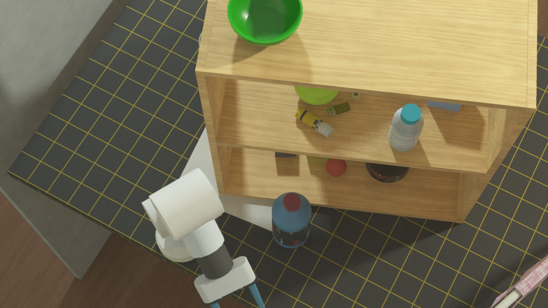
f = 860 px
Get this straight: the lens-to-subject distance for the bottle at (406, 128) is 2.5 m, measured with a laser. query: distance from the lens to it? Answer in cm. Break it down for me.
Depth ≈ 250.0 cm (your figure)
No estimate is needed, so the answer is 250.0 cm.
